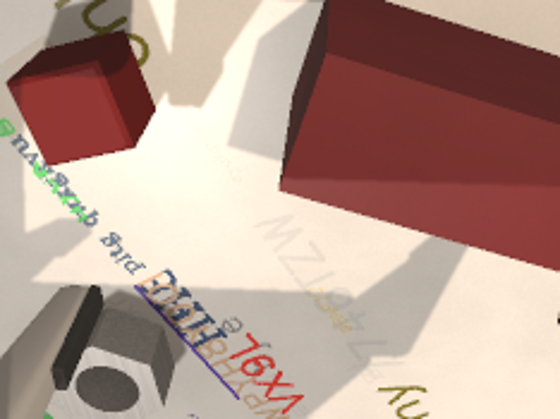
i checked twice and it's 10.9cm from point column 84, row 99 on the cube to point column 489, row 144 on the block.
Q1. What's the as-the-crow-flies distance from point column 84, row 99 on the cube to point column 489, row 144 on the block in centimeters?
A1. 10.9cm.

